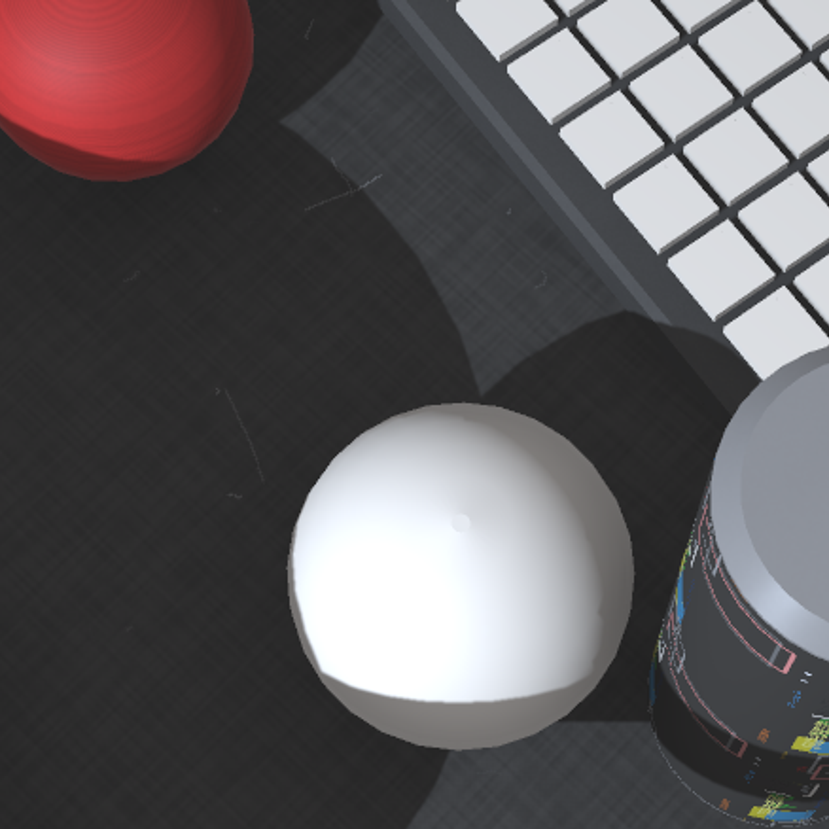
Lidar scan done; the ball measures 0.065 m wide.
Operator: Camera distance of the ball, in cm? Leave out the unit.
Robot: 41.3
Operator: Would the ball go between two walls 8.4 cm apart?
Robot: yep
